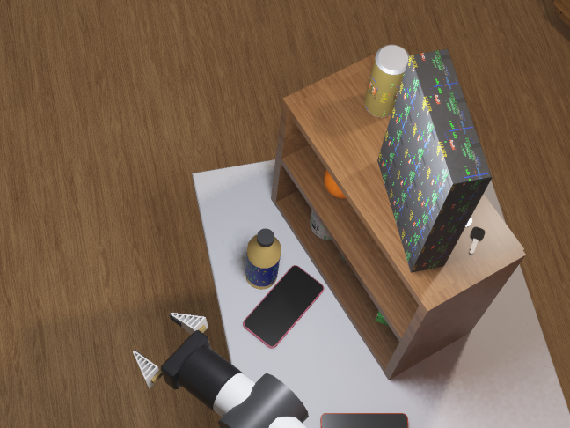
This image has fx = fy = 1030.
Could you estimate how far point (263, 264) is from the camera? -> 5.9 feet.
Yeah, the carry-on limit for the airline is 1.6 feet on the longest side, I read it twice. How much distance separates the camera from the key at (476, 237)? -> 5.1 feet.
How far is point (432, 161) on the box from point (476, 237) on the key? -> 0.9 feet.
